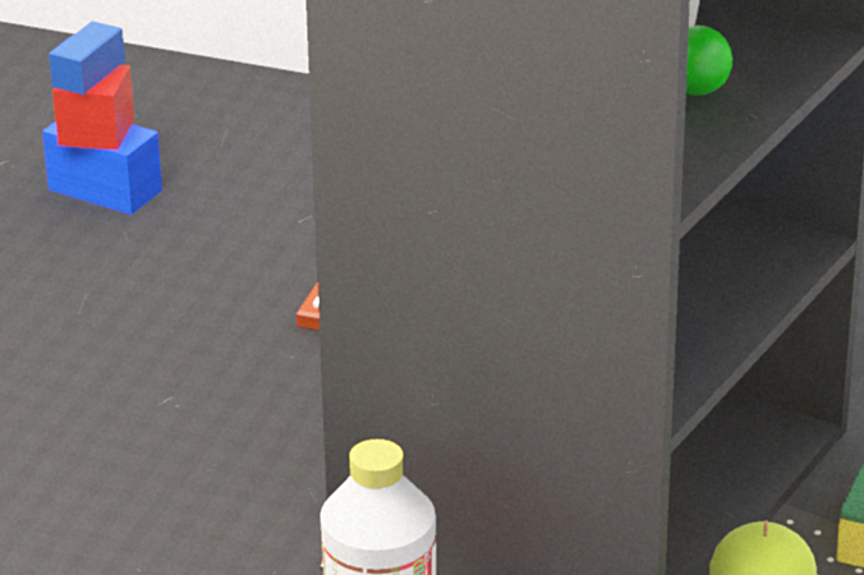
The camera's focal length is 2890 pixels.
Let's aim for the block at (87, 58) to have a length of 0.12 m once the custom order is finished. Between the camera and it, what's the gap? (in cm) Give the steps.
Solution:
Real size: about 6.5 cm
Opposite edges: (53, 84), (121, 31)
Size in pixels = sqrt((121 - 53)^2 + (84 - 31)^2) = 86 px
Depth = focal length * real size / size in pixels = 2890 * 6.5 / 86 = 218.4 cm
